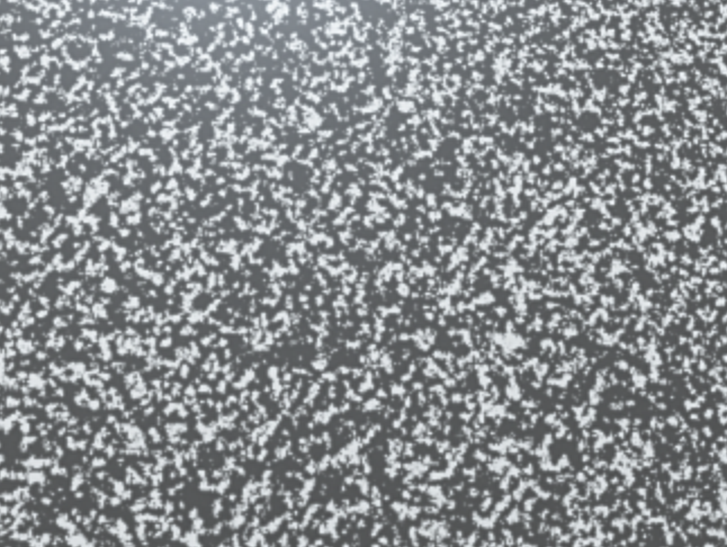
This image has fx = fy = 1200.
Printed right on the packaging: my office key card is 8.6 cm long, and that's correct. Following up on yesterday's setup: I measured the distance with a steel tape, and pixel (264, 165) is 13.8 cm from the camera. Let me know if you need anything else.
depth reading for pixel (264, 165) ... 13.8 cm
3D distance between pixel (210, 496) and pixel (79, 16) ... 5.8 cm
